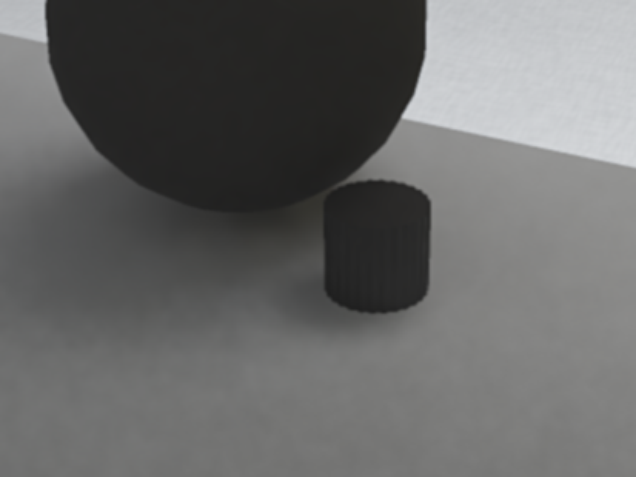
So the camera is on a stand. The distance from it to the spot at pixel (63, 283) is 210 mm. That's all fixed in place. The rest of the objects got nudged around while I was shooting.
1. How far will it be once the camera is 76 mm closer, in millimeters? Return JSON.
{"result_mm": 134}
